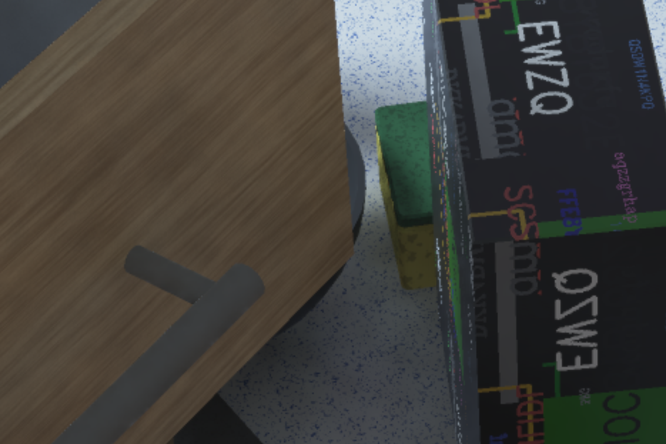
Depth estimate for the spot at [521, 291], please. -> 95.5 centimeters
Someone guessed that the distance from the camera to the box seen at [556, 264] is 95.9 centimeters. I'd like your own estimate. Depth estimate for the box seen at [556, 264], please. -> 94.8 centimeters
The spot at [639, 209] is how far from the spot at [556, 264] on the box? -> 2.8 centimeters
